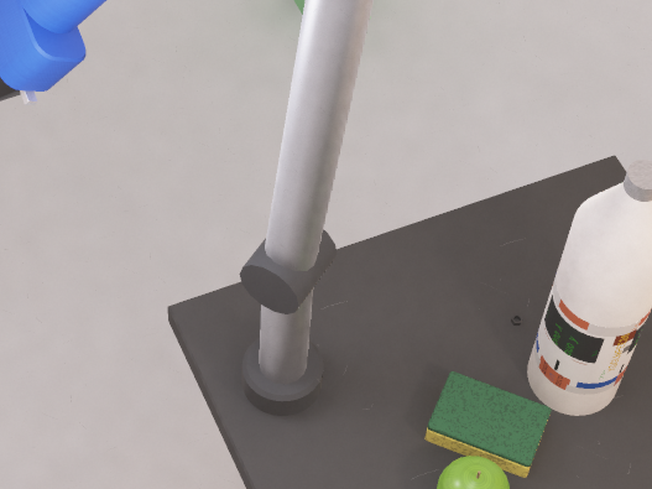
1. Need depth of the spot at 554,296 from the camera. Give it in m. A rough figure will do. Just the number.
1.3
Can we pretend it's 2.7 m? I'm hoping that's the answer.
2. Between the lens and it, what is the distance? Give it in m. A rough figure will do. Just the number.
1.3
